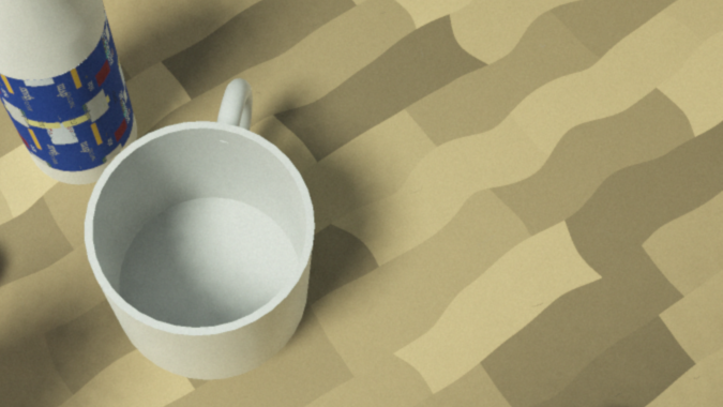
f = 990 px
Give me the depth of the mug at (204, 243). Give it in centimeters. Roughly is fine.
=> 46
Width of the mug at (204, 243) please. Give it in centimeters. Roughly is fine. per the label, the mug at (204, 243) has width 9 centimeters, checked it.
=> 9
